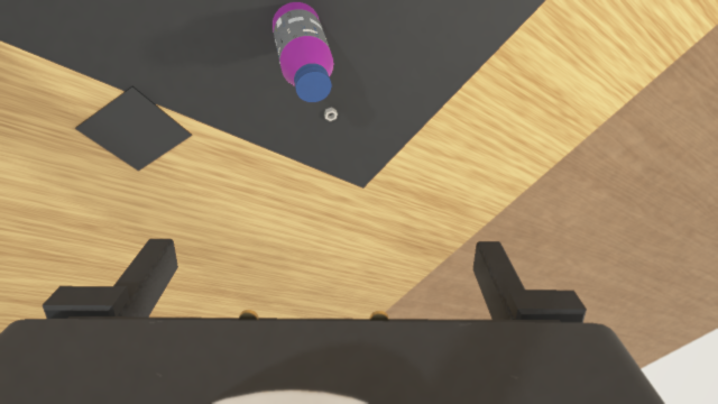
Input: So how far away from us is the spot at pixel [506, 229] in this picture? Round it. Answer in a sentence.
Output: The camera depth at the spot at pixel [506, 229] is 82 inches.
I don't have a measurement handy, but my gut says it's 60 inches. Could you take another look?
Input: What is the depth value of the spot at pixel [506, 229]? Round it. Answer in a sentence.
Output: In camera coordinates, the spot at pixel [506, 229] has a depth of 82 inches.
